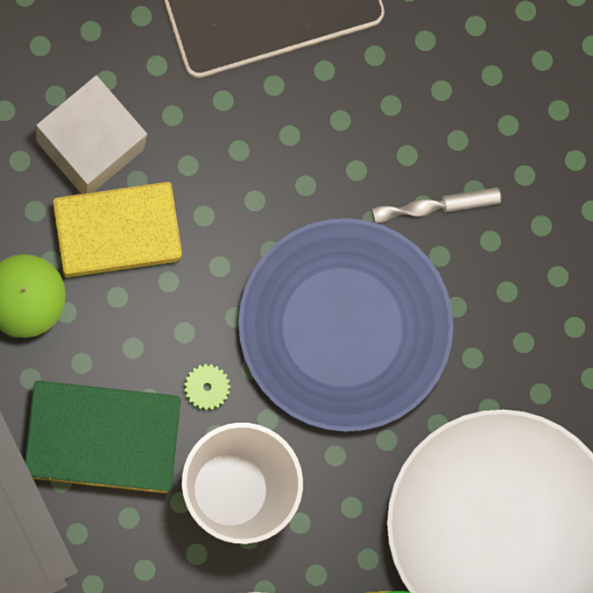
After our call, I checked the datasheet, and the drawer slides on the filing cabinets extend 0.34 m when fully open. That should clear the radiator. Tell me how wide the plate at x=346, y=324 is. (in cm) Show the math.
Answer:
Distance ≈ 158.0 cm
Opposite edges: (270, 248), (422, 400)
Apparent size = sqrt((422 - 270)^2 + (400 - 248)^2) = 215 px
Focal length ≈ 2170 px
True size = distance * apparent size / focal length = 158.0 * 215 / 2170 = 15.7 cm
